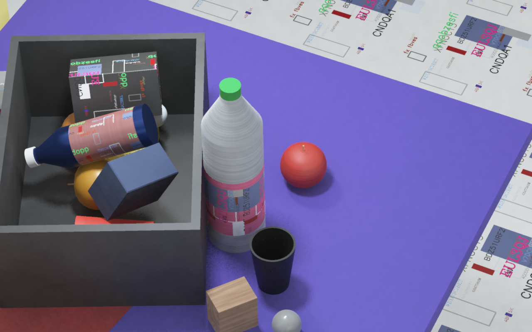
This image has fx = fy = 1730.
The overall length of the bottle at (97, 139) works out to 0.7 ft.
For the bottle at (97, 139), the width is 0.2 ft.
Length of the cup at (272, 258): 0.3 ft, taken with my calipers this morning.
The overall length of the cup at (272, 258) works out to 0.3 ft.
